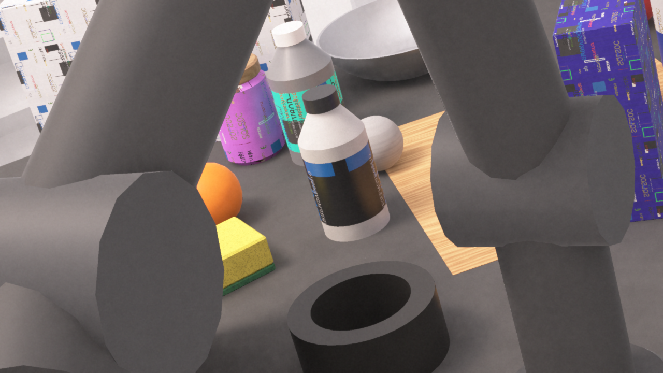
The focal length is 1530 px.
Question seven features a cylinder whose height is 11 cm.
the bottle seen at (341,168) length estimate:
13.6 cm
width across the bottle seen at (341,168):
5.7 cm
